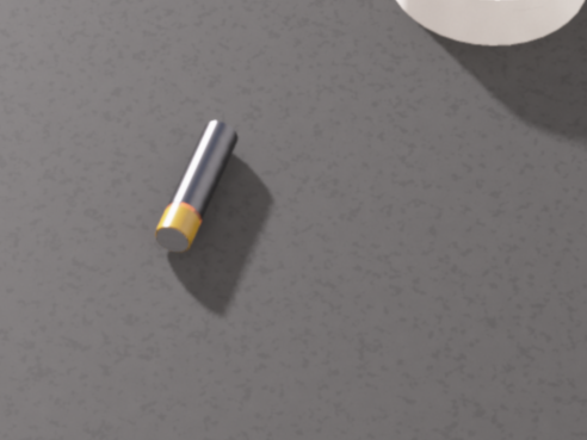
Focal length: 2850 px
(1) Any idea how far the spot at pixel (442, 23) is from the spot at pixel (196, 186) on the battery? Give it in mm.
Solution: Approx. 104 mm
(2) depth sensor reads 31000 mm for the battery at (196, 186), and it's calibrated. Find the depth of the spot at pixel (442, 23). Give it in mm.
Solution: Approx. 863 mm
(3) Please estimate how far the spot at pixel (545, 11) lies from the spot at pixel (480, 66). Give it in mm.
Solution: Approx. 26 mm
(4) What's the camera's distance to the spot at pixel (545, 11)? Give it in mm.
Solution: Approx. 859 mm
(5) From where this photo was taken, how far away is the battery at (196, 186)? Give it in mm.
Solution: I think there's been a mix-up: it looks like 808 mm, not 31000 mm.
